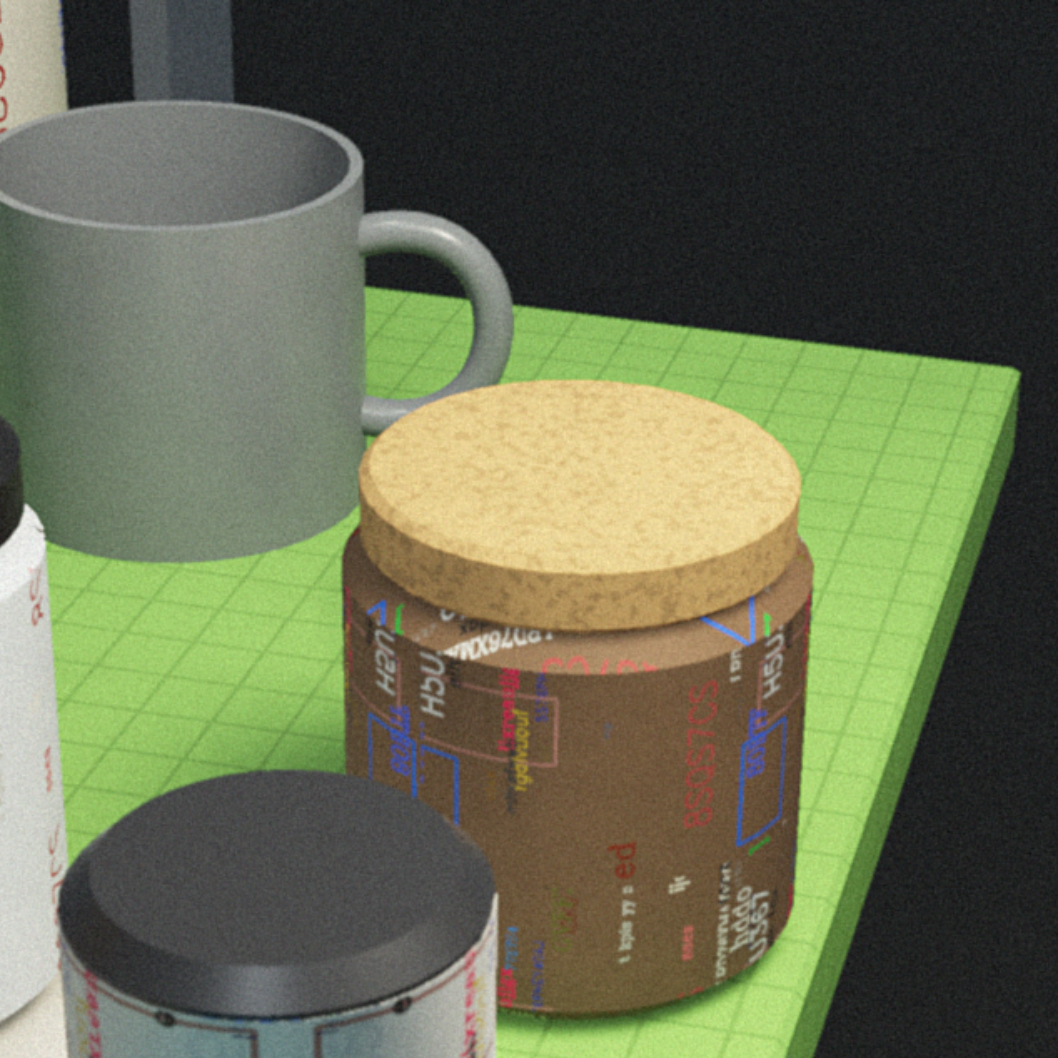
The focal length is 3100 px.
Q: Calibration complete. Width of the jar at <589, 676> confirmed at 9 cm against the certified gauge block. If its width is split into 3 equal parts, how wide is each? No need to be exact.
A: It works out to 3 cm.
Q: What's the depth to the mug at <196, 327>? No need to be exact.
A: 76 cm from the camera.
